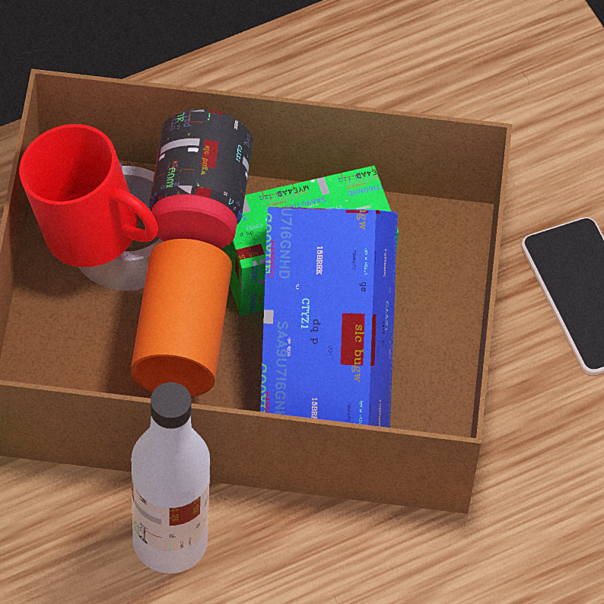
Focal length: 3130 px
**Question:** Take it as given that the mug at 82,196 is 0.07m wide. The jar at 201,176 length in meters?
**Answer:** approx. 0.09m

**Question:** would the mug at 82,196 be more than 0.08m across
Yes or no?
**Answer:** no

